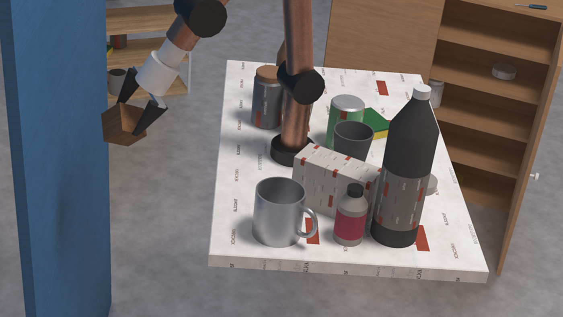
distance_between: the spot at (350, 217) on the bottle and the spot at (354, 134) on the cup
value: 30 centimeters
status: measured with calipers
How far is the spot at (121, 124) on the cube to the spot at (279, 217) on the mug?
Approx. 33 centimeters
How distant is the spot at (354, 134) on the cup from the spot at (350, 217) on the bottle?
30 centimeters
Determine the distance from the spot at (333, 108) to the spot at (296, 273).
Approx. 113 centimeters
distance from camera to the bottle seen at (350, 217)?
Approx. 150 centimeters
